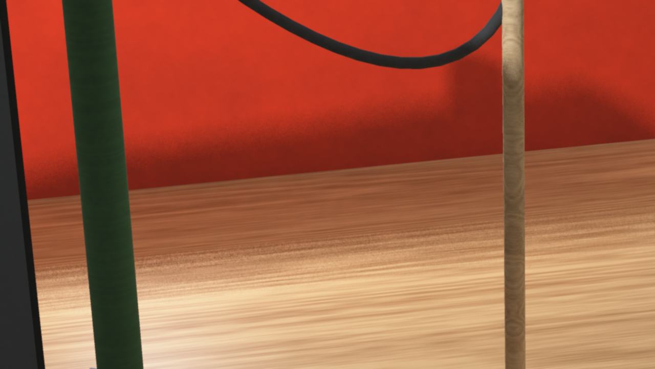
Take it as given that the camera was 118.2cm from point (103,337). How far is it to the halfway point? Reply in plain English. Going by the figure you gave, it's 59.1cm.
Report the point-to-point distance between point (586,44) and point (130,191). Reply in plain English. 42.4cm
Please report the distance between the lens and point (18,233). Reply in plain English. Depth: 73.8cm.
